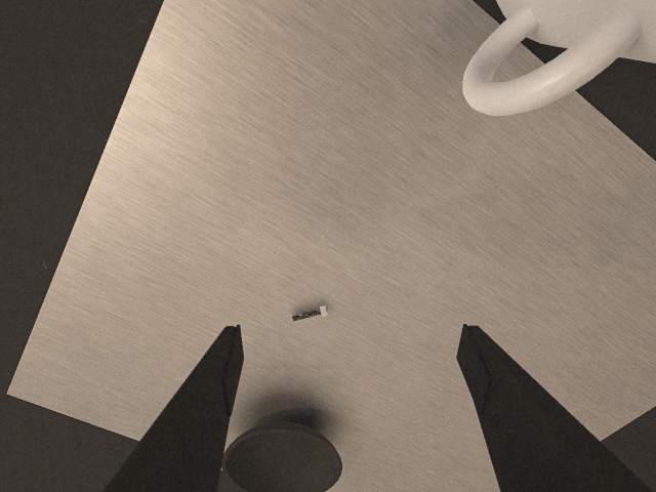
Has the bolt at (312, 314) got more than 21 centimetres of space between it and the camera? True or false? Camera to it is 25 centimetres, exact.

True

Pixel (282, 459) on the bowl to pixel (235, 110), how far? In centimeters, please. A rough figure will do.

27

